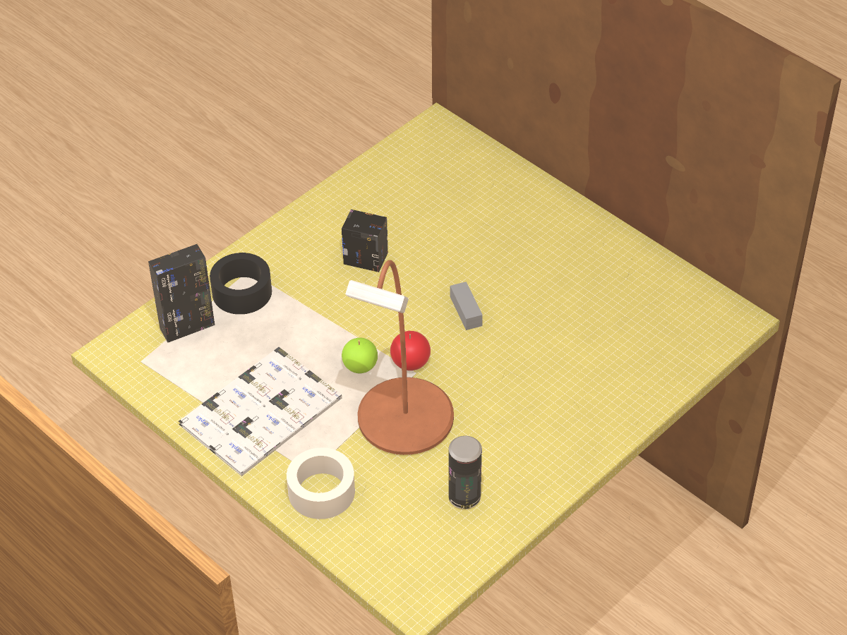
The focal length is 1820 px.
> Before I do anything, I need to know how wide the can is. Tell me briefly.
Around 0.05 m, I'd say.
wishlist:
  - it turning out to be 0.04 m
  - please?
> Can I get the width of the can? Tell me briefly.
About 0.05 m across.
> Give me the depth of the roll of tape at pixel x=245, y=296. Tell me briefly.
I'd estimate 3.24 m.
